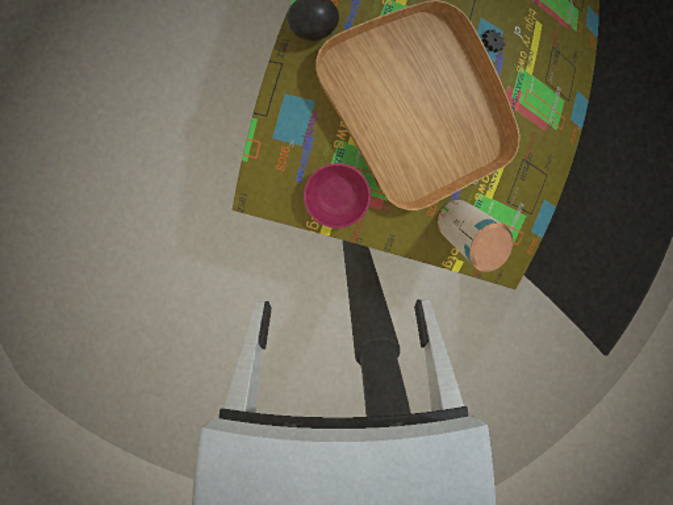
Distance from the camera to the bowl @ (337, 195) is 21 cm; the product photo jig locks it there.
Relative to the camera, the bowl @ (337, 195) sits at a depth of 21 cm.
